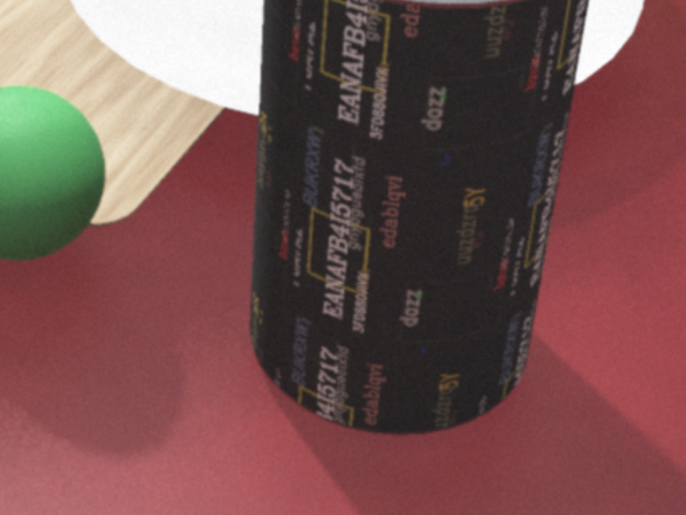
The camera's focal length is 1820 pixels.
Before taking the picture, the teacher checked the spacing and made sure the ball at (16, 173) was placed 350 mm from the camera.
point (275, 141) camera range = 314 mm
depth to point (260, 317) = 344 mm
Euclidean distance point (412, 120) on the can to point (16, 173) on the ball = 94 mm
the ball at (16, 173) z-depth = 350 mm
